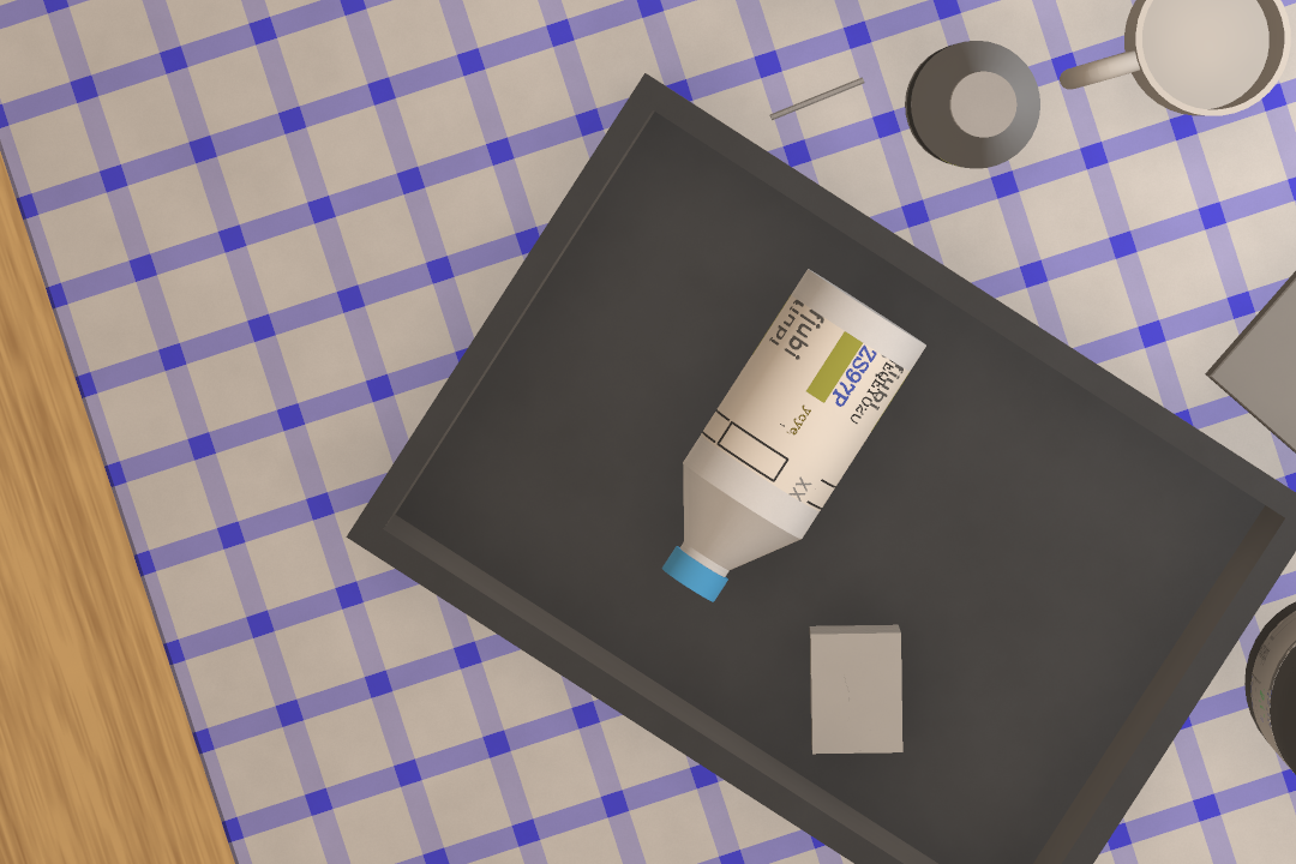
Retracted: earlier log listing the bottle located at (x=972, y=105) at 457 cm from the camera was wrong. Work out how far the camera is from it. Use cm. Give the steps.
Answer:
Actual size ≈ 6.3 cm
Edge pixels: (905, 105), (1039, 105)
Size in the image = 1039 - 905 = 134 px
Focal length ≈ 6830 px
Depth = focal length * actual size / size in the image = 6830 * 6.3 / 134 = 321.1 cm
